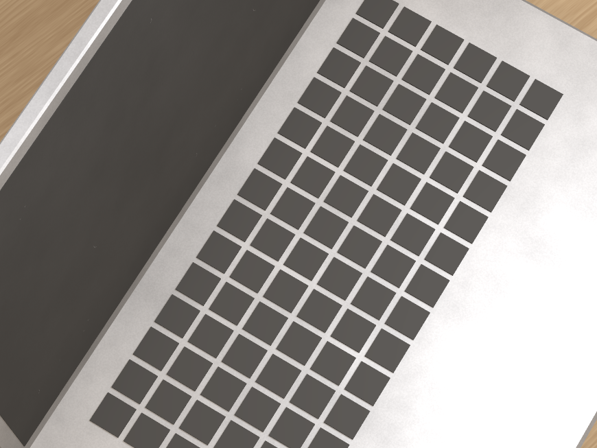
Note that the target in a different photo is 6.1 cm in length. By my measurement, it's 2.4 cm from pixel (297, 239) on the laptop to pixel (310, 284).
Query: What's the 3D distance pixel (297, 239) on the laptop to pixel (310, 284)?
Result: 2.4 cm.
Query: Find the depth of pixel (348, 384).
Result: About 97.9 cm.
